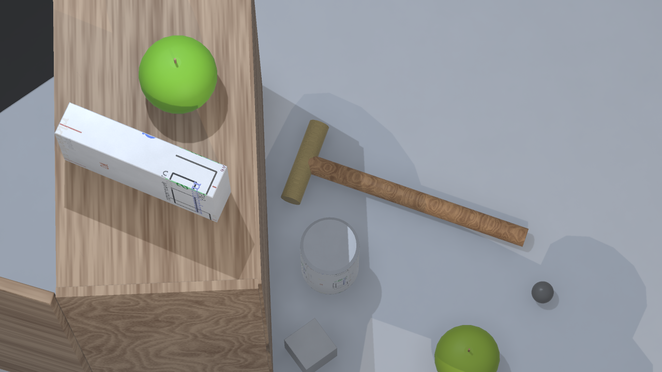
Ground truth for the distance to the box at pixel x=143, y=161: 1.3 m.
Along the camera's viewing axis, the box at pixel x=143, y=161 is 1.3 m out.
